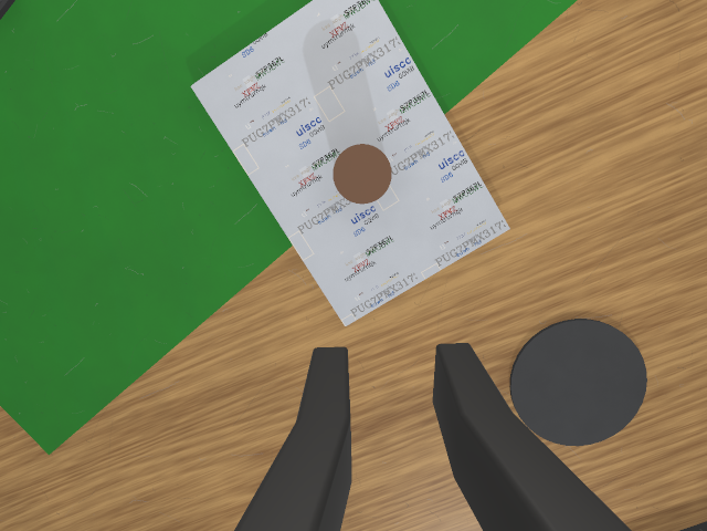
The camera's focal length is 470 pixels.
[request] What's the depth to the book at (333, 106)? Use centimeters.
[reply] Around 32.8 cm.
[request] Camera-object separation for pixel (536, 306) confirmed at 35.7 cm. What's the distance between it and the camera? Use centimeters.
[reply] It's 35.7 cm away.
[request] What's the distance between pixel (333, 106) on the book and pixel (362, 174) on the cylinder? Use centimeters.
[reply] It comes to 7 cm.
